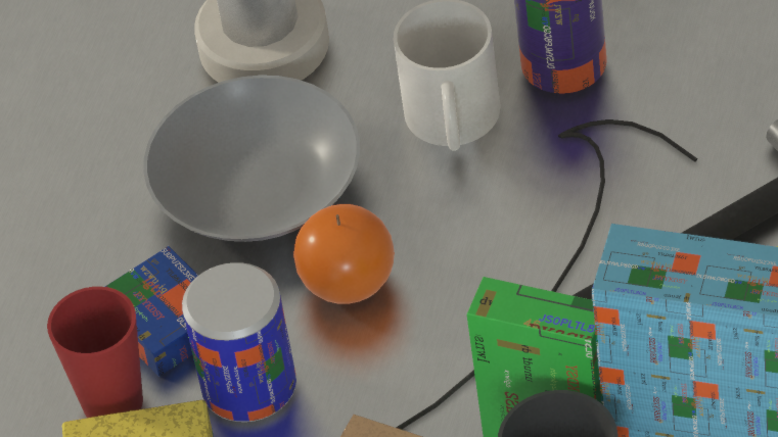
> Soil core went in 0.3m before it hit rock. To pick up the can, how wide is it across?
0.07m.
